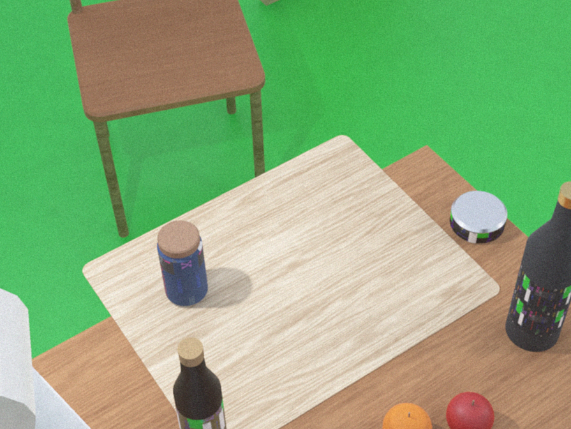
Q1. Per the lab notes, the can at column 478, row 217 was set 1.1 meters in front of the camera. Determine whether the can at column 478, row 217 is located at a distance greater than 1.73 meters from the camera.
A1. no

